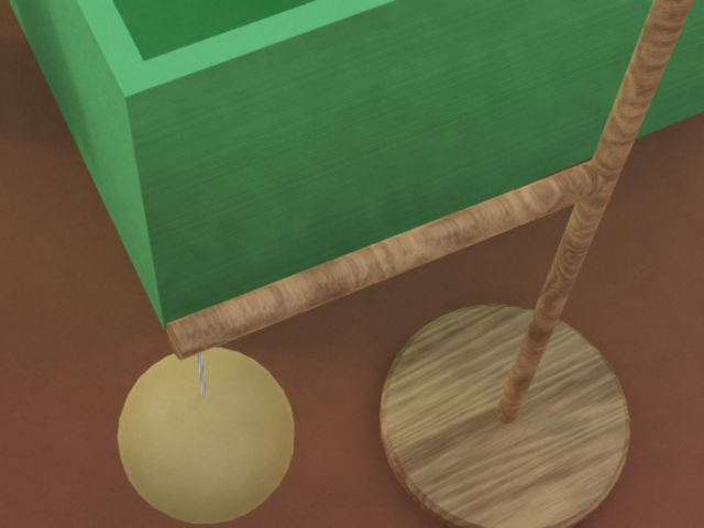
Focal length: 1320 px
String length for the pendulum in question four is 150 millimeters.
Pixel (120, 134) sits 590 millimeters from the camera.
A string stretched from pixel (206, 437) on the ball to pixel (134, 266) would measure 289 millimeters.
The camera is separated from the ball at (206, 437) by 470 millimeters.
